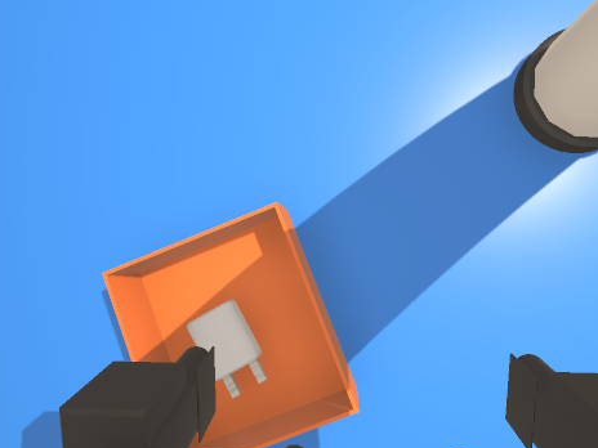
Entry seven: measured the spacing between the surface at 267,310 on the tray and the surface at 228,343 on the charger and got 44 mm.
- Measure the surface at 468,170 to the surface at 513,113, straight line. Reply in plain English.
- It comes to 66 mm.
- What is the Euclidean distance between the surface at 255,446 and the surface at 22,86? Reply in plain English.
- Straight line: 406 mm.
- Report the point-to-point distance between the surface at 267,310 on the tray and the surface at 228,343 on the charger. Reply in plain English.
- Straight line: 44 mm.
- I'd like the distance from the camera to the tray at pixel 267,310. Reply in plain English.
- It's 359 mm away.
